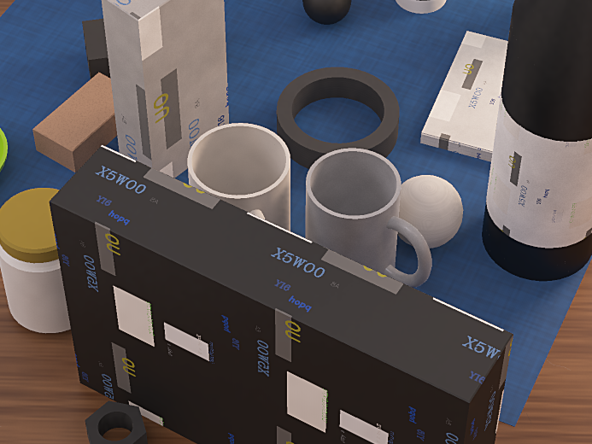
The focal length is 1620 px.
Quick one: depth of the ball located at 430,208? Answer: roughly 121.5 centimeters
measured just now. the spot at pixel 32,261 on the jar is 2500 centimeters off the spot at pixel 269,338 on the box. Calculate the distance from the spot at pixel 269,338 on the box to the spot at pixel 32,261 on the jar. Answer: It looks closer to 22.7 centimeters, so I'd double-check that 2500 centimeters.
